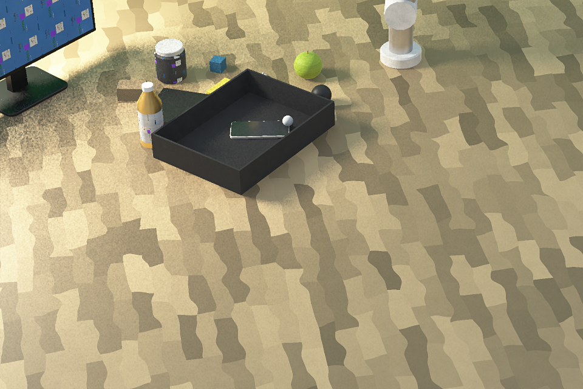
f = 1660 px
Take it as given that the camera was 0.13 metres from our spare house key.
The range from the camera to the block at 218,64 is 4.7 metres.
